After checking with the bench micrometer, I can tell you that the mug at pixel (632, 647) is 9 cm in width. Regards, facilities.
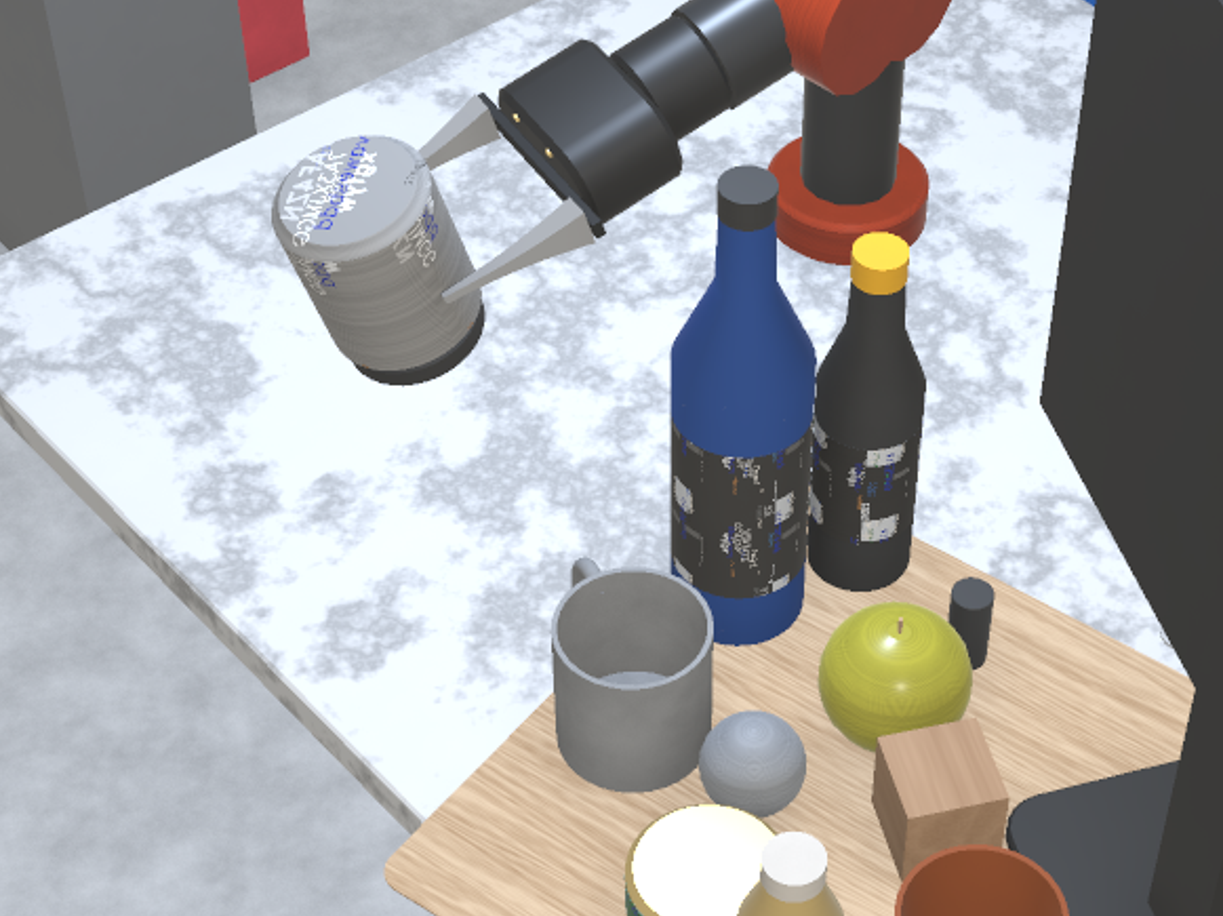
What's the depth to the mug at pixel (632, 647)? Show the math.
Real size ≈ 9.0 cm (from the question)
Edge pixels: (554, 675), (712, 675)
Size in the image = 712 − 554 = 158 px
Focal length ≈ 2640 px
Depth = focal length × real size / size in the image = 2640 × 9.0 / 158 = 150.4 cm
